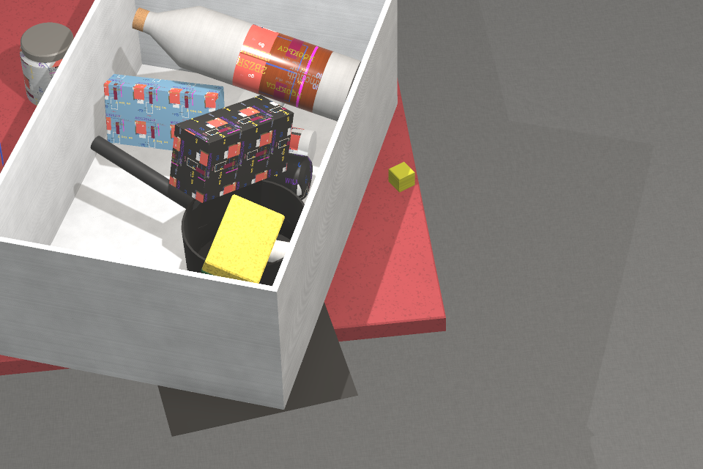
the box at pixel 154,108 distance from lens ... 2.93 m.
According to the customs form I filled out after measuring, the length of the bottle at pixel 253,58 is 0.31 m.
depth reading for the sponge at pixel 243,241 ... 2.7 m.
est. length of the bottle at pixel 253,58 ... 0.31 m.
